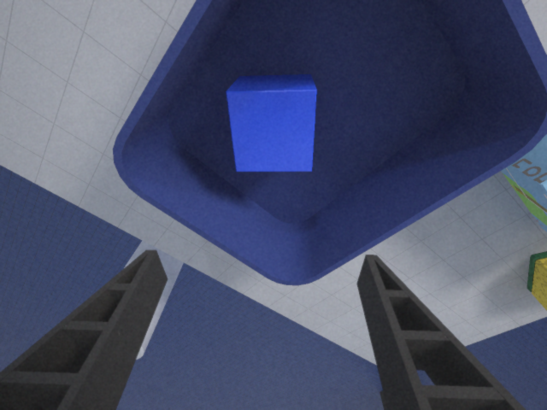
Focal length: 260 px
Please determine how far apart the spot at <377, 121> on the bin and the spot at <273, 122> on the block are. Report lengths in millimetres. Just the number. 87
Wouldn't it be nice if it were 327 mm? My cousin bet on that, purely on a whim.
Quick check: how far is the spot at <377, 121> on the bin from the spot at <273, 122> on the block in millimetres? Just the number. 87
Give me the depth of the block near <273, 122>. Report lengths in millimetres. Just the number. 145
